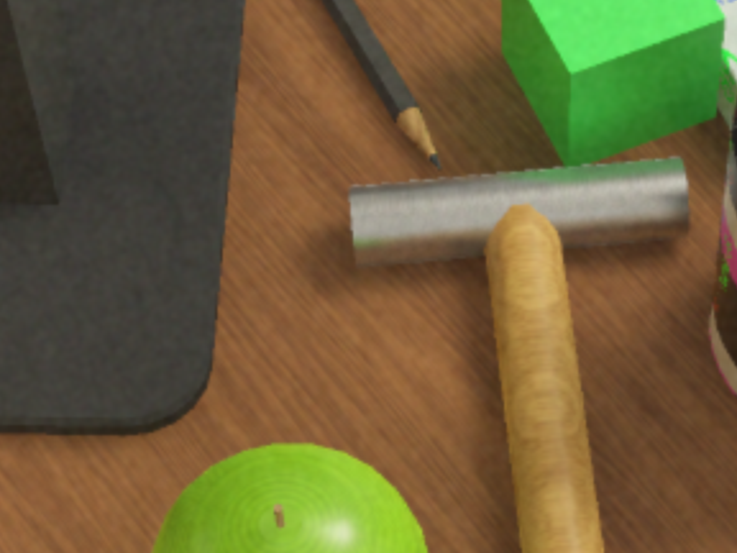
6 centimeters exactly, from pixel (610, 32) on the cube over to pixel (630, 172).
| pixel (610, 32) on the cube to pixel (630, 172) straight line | 6 centimeters |
